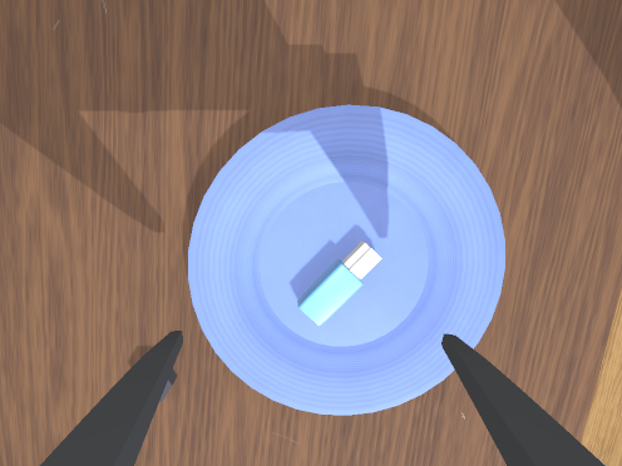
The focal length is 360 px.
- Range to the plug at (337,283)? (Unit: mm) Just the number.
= 173
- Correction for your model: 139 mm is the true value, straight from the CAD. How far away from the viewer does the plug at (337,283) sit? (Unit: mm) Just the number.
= 139
